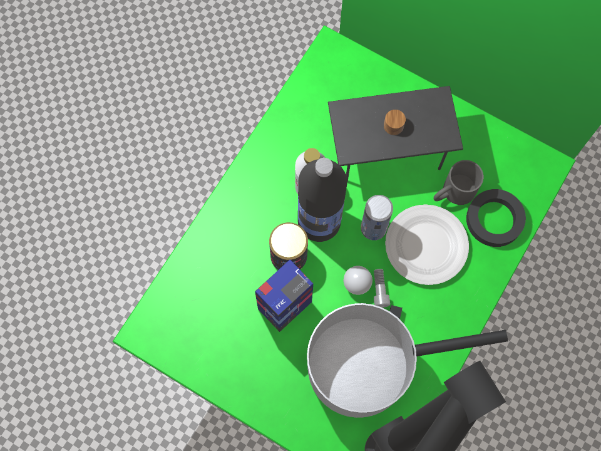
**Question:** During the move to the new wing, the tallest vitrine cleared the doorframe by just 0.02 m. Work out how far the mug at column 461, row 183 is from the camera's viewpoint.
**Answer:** 1.92 m

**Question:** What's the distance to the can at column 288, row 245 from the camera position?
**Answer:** 1.77 m

